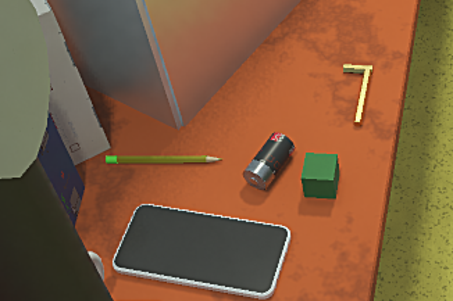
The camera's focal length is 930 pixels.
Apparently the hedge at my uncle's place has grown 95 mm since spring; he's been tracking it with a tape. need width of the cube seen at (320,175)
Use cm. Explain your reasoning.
Distance from the camera ≈ 81.7 cm
Opposite edges: (302, 174), (338, 176)
Size in the image = √((338 - 302)² + (176 - 174)²) = 36 px
Physical size = distance from the camera × size in the image / focal length = 81.7 × 36 / 930 = 3.2 cm
